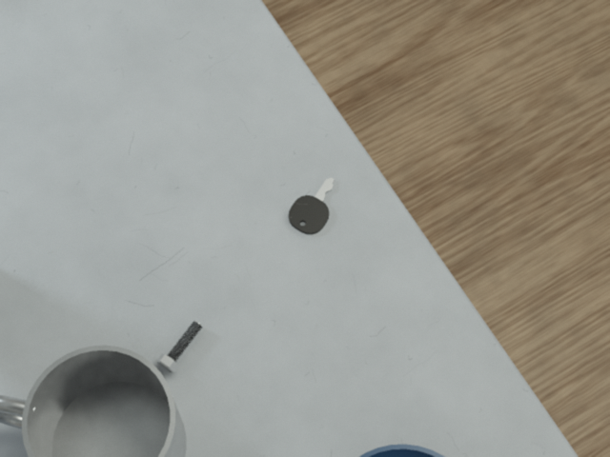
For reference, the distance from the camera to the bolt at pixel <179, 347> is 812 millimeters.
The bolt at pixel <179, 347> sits 812 millimeters from the camera.
